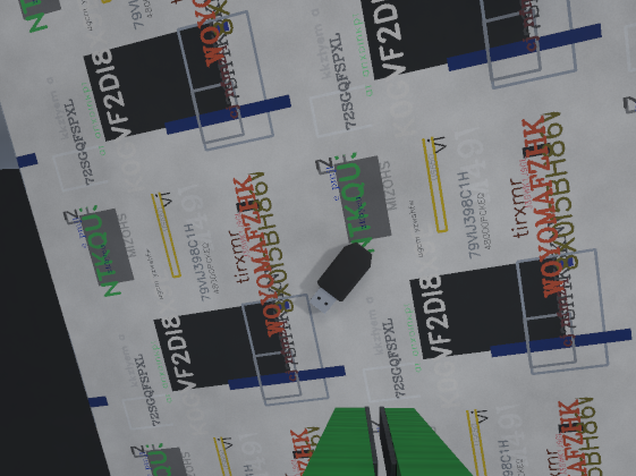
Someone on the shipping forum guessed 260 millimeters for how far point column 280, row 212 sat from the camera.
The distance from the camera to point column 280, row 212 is 270 millimeters.
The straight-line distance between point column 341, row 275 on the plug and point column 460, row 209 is 76 millimeters.
